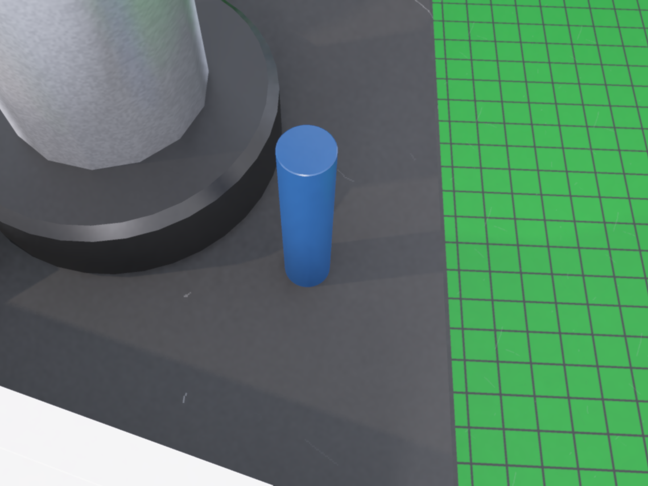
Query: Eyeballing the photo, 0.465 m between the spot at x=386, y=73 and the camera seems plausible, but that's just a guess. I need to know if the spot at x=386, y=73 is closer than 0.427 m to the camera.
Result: Yes.
